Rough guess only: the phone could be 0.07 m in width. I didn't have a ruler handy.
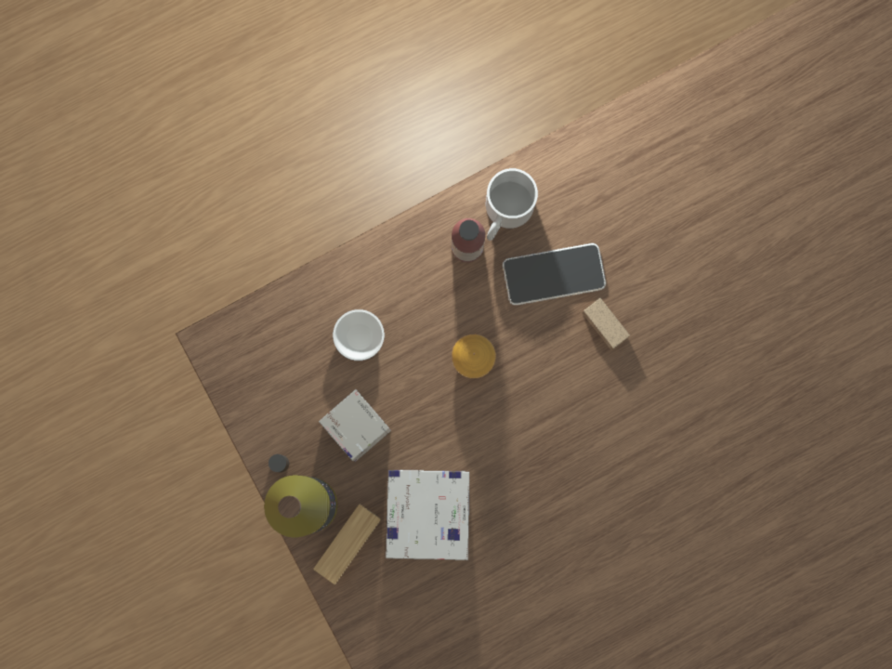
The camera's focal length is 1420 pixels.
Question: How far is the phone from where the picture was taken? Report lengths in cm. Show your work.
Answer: True span ≈ 7.5 cm
Edge pixels: (549, 251), (558, 296)
Span in pixels = √((558 − 549)² + (296 − 251)²) = 46 px
Depth = focal length × true span / span in pixels = 1420 × 7.5 / 46 = 231.5 cm
